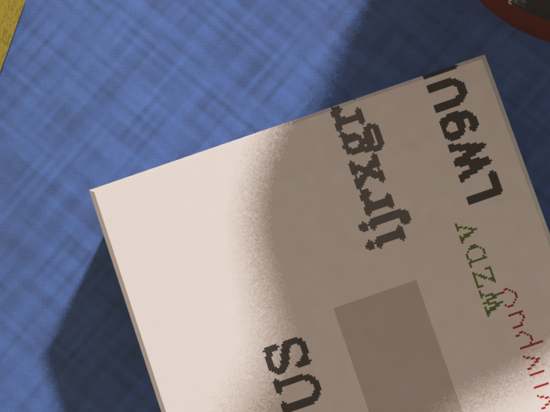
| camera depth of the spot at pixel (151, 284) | 0.53 m |
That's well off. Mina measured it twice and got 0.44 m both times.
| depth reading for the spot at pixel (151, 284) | 0.44 m |
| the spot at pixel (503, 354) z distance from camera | 0.43 m |
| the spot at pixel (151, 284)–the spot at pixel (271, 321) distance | 0.02 m |
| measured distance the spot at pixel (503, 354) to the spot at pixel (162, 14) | 0.08 m |
